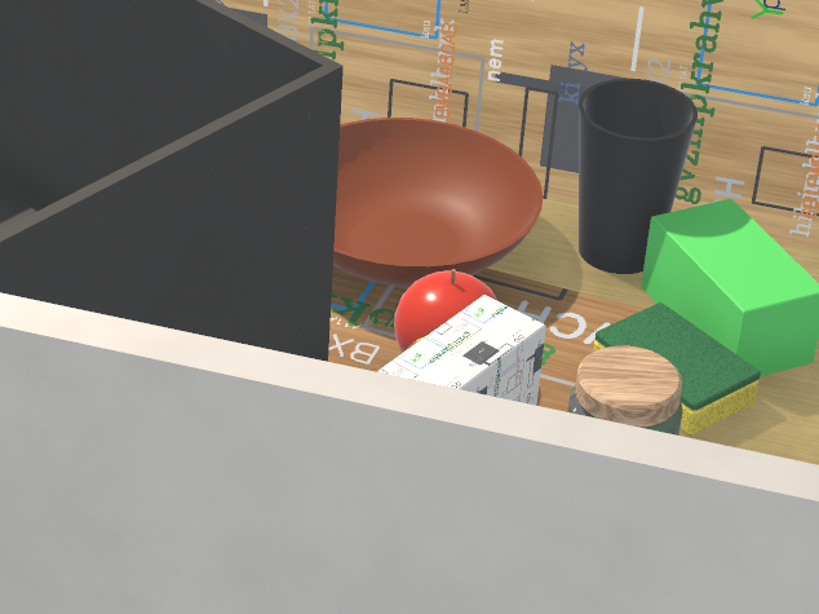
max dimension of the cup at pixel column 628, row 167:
0.13m
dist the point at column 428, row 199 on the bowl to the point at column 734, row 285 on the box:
0.25m
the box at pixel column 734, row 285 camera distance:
1.46m
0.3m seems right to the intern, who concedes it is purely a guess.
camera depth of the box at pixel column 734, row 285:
1.46m
